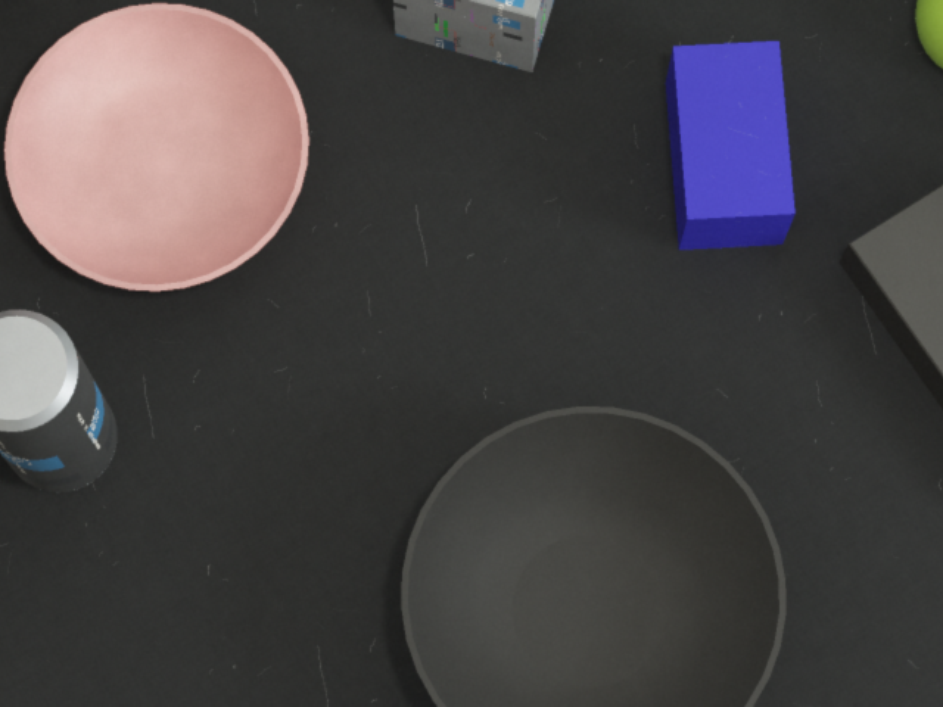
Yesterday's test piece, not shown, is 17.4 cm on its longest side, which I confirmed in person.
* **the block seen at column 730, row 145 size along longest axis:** 9.5 cm
